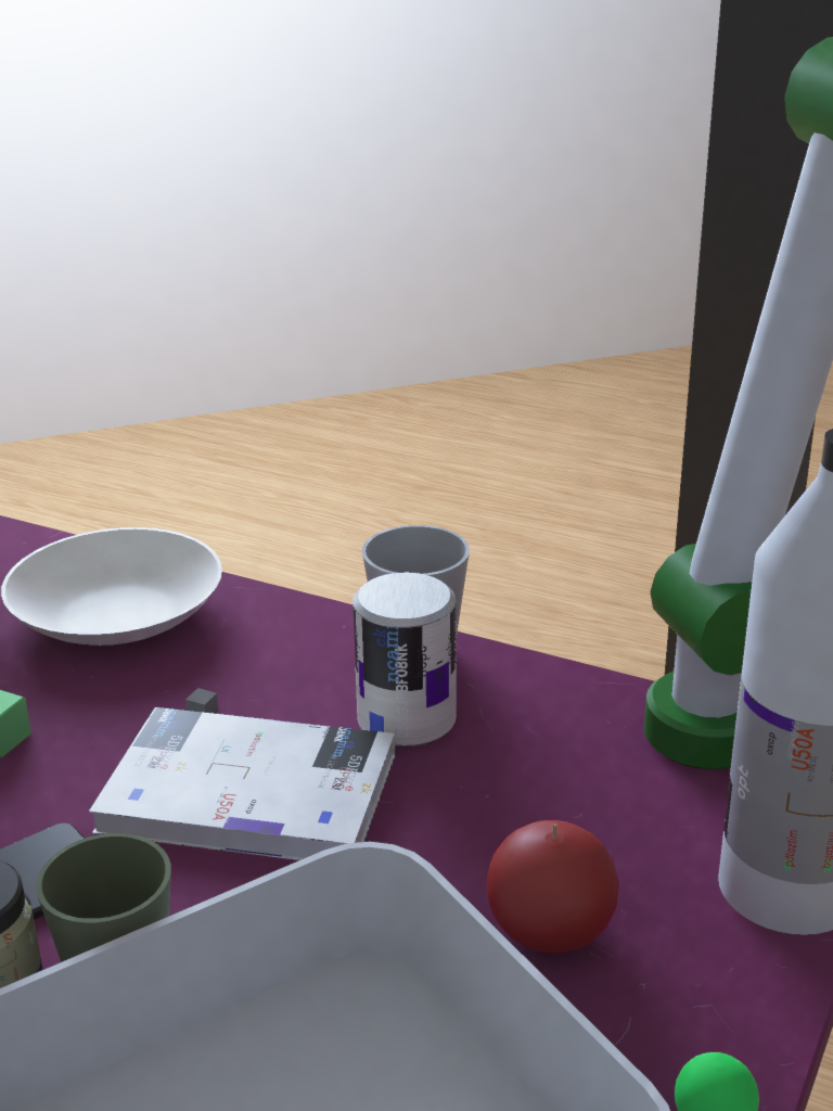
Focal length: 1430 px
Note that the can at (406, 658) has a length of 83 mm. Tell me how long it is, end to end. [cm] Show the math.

Actual size ≈ 8.3 cm (given)
There's nothing to calculate: the length is 8.3 cm.
